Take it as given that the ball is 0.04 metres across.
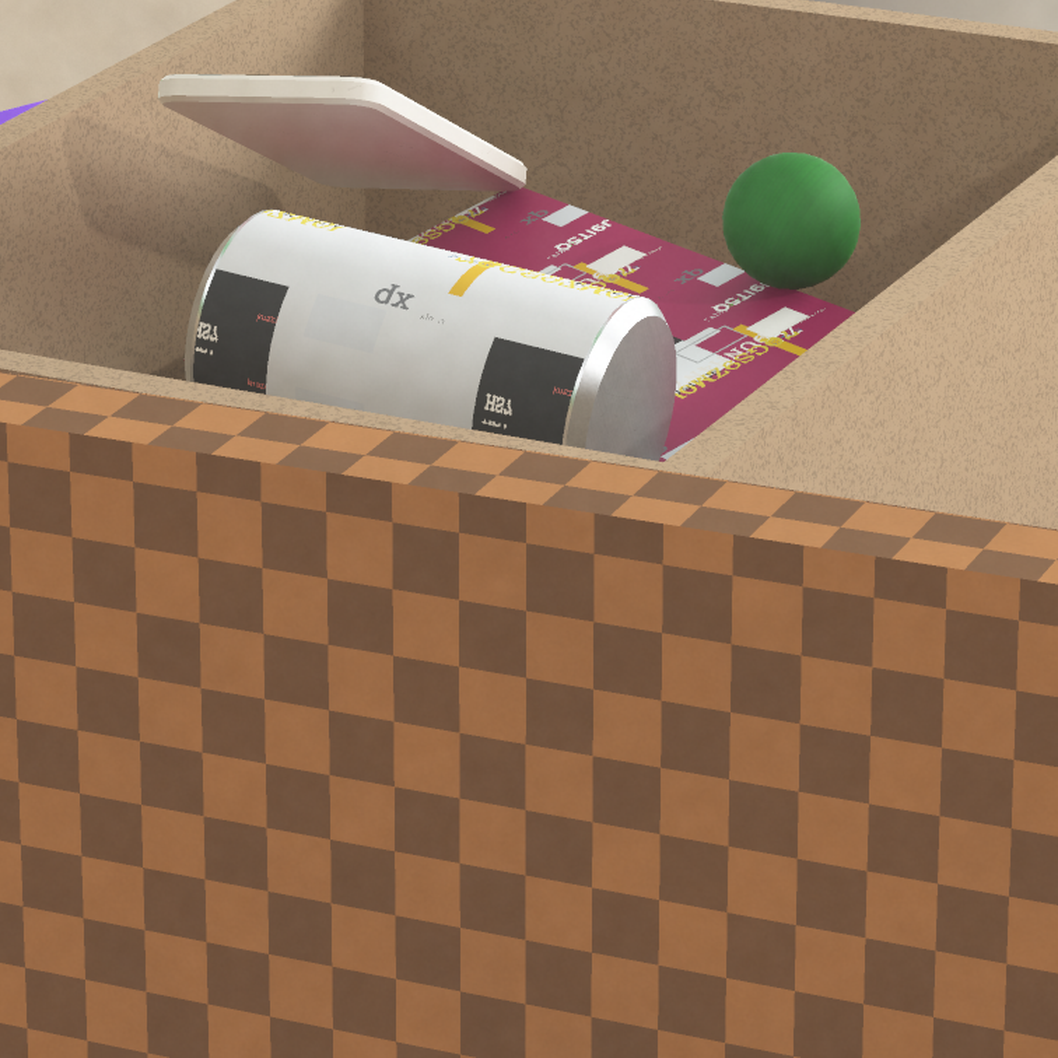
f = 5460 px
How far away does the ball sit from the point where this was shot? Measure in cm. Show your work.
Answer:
Real span = 4.0 cm (your figure)
Edge pixels: (722, 221), (859, 221)
Span in pixels = 859 - 722 = 137 px
Distance from the camera = focal length * real span / span in pixels = 5460 * 4.0 / 137 = 159.4 cm
